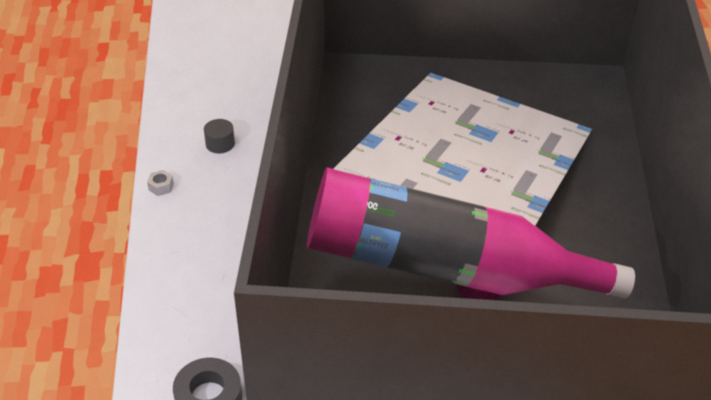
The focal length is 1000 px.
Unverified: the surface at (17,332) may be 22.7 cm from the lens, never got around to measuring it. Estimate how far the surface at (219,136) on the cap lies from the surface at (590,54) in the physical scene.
48.5 cm

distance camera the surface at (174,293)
102 cm

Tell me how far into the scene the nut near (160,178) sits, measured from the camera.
113.2 cm

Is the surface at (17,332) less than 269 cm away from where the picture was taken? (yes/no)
yes

